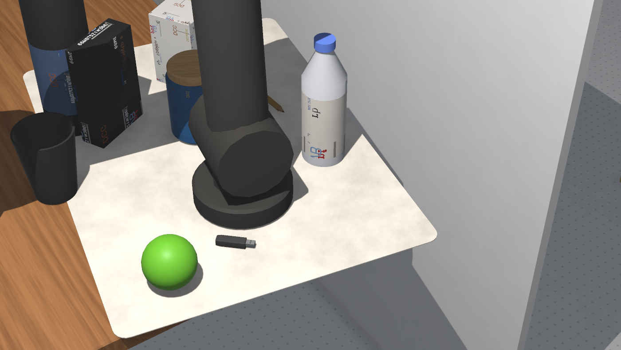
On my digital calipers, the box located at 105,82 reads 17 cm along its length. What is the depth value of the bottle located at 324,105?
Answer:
132 cm
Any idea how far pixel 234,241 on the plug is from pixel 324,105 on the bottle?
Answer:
23 cm
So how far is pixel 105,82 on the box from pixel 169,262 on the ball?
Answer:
34 cm
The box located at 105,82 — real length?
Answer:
17 cm
